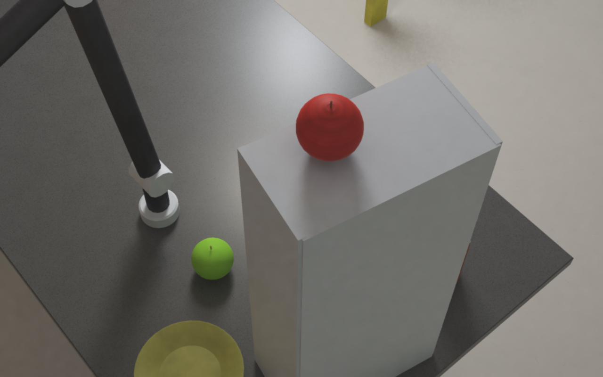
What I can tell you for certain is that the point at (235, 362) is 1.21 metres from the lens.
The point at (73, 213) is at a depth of 1.36 metres.
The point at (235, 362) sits 1.21 metres from the camera.
